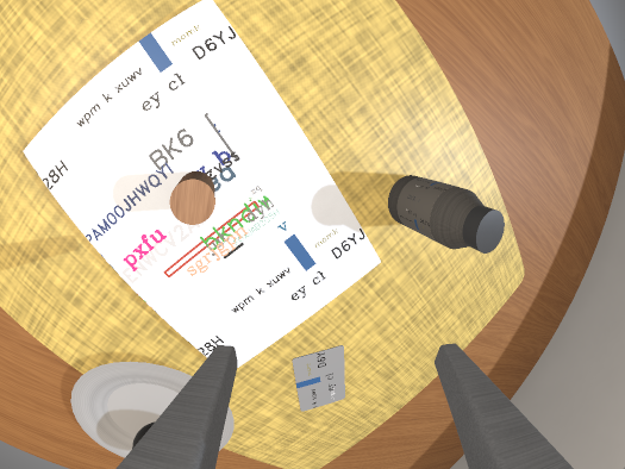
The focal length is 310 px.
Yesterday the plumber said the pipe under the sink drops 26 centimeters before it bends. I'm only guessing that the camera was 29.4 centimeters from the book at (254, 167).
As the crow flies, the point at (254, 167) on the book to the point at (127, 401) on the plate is 25.6 centimeters.
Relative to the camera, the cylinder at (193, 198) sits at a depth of 15.4 centimeters.
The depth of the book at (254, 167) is 20.1 centimeters.
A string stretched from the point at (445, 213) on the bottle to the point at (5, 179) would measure 33.1 centimeters.
